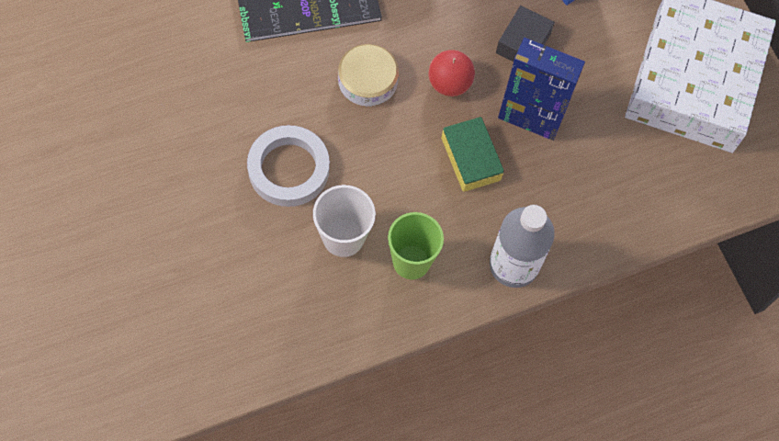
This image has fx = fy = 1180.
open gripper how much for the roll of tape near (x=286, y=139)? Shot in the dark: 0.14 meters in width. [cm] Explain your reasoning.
Depth ≈ 160.5 cm
Edge pixels: (247, 166), (328, 166)
Size in pixels = 328 − 247 = 81 px
Physical size = depth × size in pixels ÷ focal length = 160.5 × 81 ÷ 1180 = 11.0 cm
